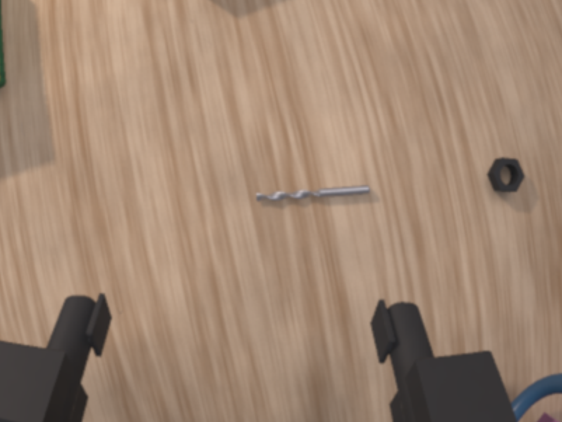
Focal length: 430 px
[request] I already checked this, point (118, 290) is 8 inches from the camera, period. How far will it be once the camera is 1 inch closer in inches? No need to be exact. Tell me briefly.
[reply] It works out to 7 inches.
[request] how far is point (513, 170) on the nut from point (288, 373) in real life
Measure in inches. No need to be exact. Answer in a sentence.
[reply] The Euclidean distance from point (513, 170) on the nut to point (288, 373) measures 6 inches.
